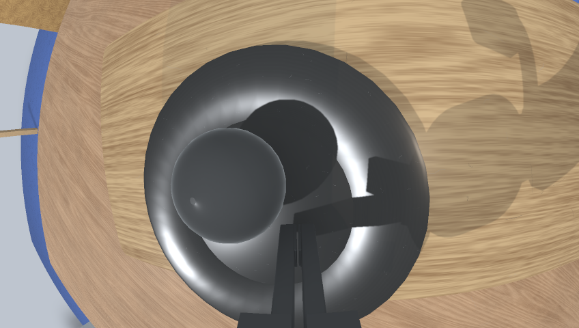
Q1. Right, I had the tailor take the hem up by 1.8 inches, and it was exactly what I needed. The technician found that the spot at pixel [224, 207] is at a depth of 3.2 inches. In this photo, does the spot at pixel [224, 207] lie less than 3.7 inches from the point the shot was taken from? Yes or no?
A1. yes

